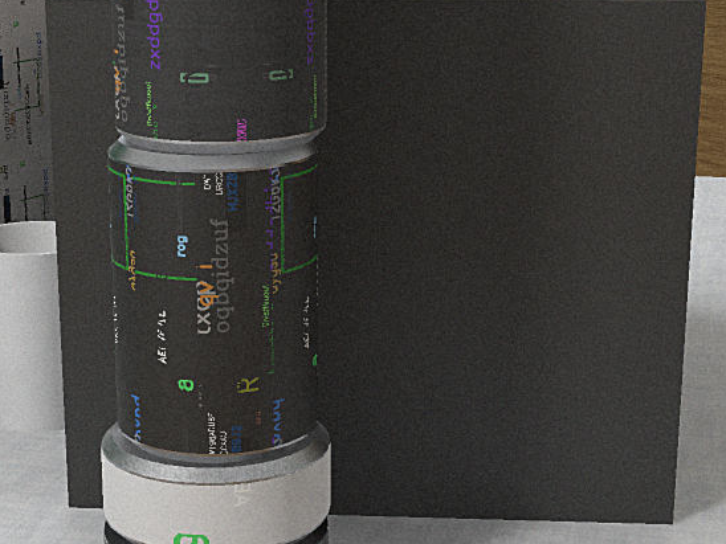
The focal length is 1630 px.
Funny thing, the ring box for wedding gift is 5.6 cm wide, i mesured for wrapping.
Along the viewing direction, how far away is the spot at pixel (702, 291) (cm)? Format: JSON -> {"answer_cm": 104.5}
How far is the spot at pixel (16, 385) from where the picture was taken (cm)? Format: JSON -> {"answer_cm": 78.4}
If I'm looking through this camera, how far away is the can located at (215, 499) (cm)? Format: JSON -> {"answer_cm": 56.4}
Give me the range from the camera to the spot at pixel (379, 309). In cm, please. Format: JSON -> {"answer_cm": 67.4}
